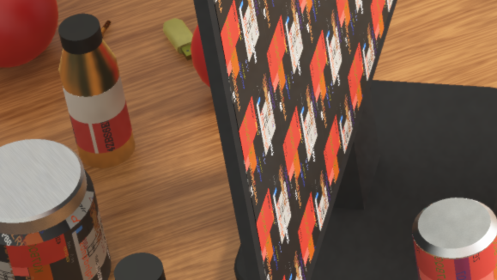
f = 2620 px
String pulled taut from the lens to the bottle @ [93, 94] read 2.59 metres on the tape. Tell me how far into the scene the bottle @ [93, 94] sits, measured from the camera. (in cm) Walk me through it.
Depth = 259.0 cm (from the question)
So the depth is 259.0 cm.
